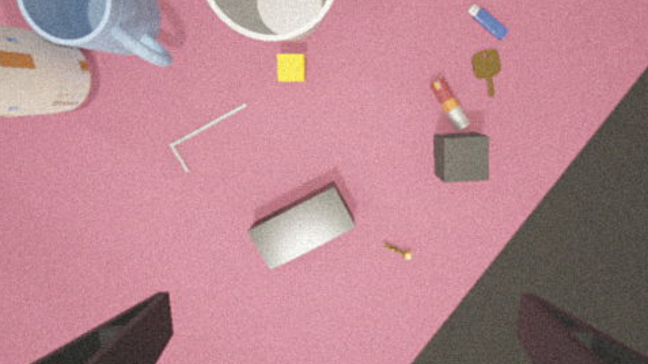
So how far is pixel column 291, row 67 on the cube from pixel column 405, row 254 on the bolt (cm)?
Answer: 21.2 centimetres
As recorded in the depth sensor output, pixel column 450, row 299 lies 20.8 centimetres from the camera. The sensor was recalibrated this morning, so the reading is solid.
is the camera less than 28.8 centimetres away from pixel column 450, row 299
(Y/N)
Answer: Y
